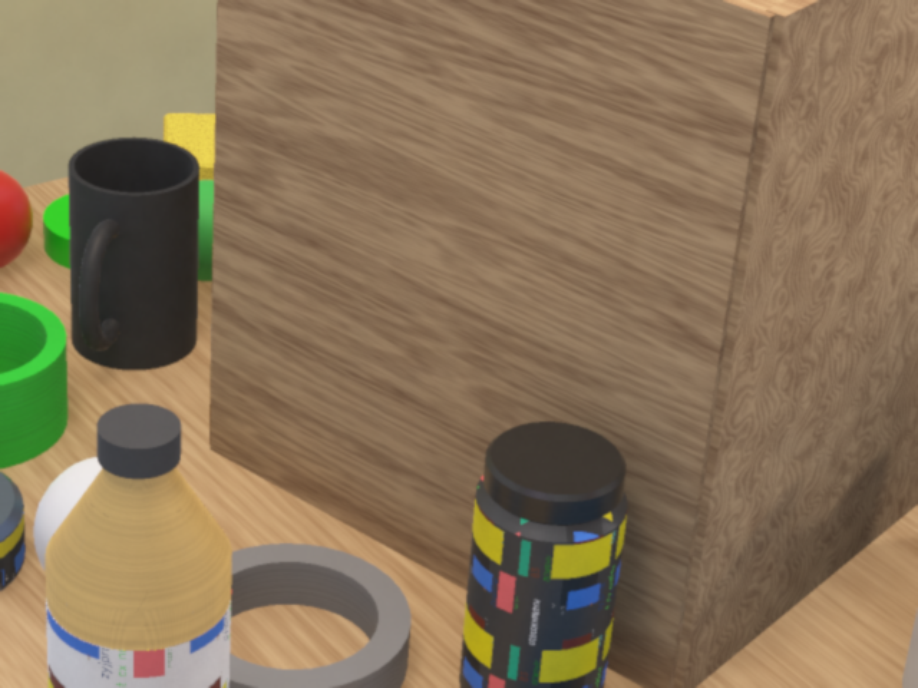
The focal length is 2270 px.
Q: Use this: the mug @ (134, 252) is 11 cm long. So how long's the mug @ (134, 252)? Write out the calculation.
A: Physical span = 11.0 cm, as given
There's nothing to calculate: the length is 11.0 cm.
